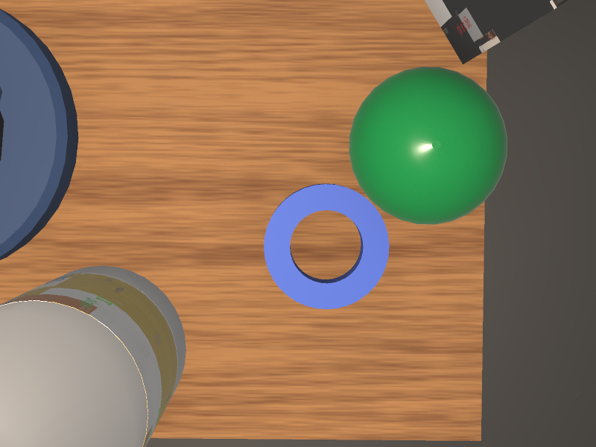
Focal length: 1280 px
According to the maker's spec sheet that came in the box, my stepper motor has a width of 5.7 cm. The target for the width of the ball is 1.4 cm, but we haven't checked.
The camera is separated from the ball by 50.9 cm.
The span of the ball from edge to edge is 6.5 cm.
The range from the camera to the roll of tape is 55.9 cm.
